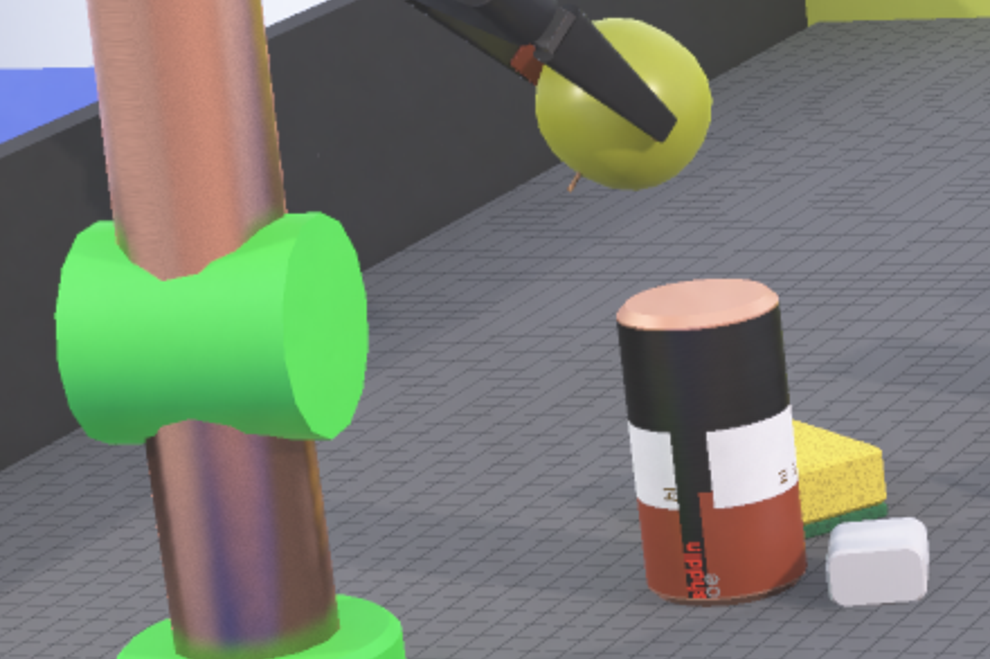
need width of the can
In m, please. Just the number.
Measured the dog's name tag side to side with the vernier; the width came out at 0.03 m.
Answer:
0.07
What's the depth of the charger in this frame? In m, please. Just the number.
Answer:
1.86
